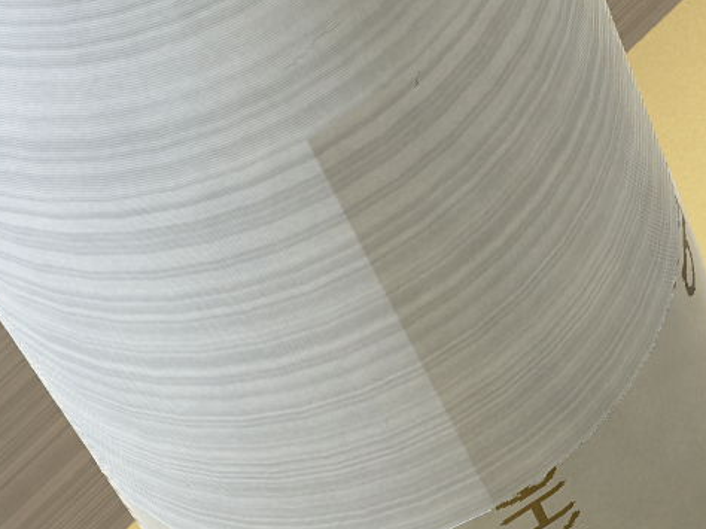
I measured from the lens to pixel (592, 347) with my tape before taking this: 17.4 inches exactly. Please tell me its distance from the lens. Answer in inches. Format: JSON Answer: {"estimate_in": 17.4}
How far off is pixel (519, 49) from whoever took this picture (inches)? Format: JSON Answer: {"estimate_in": 15.8}
